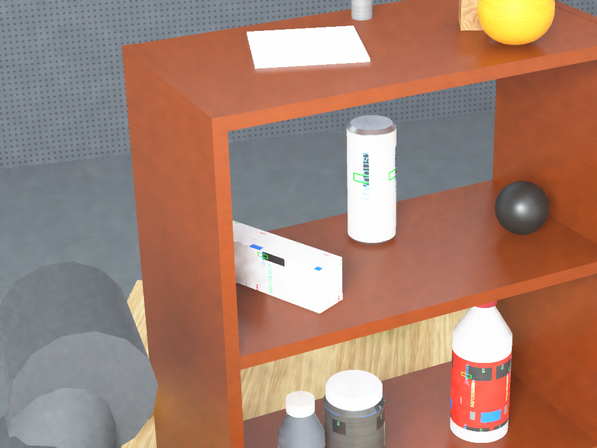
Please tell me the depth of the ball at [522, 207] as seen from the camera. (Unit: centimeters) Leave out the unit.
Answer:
141
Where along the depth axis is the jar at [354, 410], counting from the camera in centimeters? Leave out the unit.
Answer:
136
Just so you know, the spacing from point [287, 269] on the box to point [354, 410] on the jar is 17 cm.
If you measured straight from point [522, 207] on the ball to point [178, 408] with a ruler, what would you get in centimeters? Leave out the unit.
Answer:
42
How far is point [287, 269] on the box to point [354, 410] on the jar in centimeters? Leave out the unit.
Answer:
17
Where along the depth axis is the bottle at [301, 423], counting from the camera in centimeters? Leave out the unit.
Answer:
132
